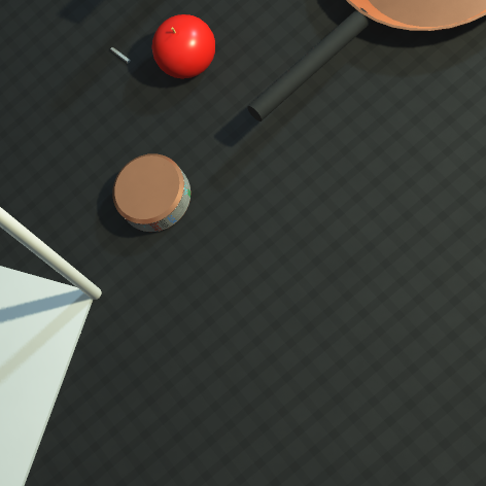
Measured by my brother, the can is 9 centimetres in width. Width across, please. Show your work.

Real size ≈ 9.0 cm (given)
No estimate is needed, so the answer is 9.0 cm.
